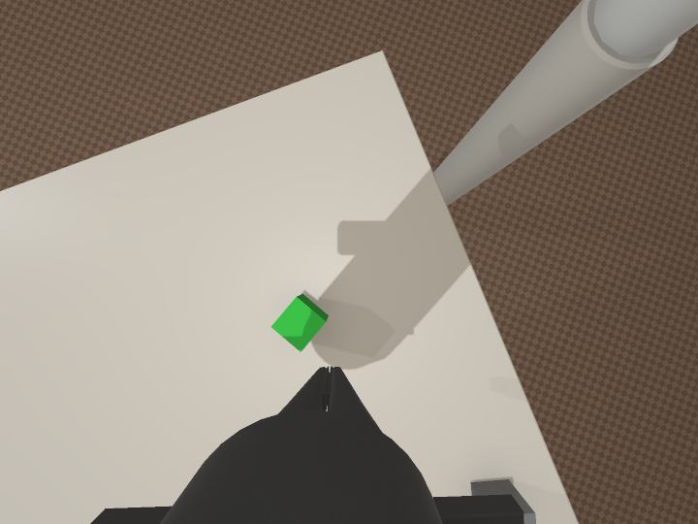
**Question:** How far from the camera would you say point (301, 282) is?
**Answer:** 23.2 cm

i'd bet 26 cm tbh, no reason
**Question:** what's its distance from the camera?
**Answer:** 23.2 cm

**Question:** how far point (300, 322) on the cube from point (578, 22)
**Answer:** 35.8 cm

